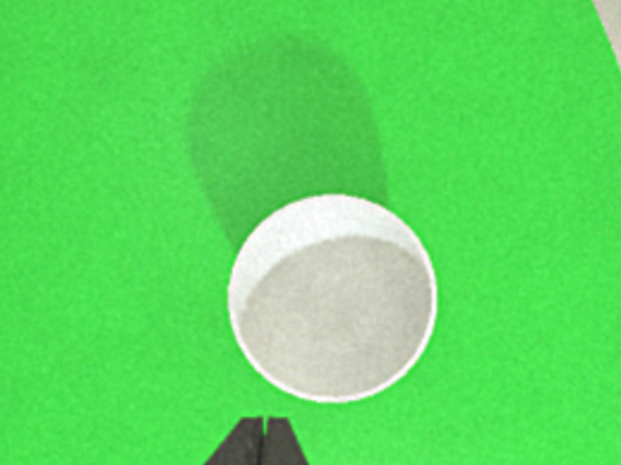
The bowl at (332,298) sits 36.1 centimeters from the camera.
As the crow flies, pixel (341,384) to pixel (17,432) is 27.4 centimeters.
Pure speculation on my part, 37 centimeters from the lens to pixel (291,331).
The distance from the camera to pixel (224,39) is 38.2 centimeters.
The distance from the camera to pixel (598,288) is 35.3 centimeters.
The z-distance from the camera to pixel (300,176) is 37.2 centimeters.
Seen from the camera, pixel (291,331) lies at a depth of 35.6 centimeters.
